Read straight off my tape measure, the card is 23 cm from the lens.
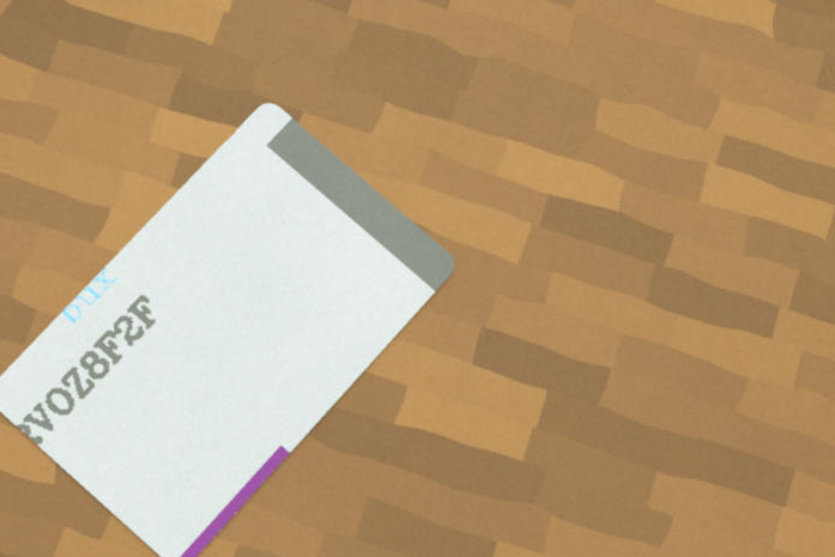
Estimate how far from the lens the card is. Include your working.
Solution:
Distance from the camera = 23.0 cm, as given
So the depth is 23.0 cm.
